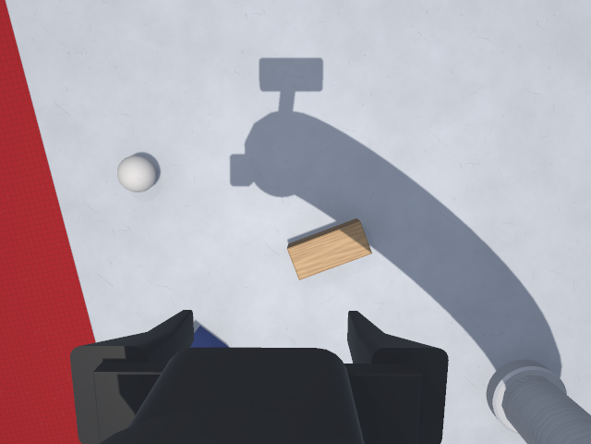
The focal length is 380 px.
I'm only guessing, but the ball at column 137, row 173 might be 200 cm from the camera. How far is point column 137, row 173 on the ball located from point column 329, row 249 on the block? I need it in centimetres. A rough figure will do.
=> about 23 cm
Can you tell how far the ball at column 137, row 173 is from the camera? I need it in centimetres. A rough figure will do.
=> about 42 cm
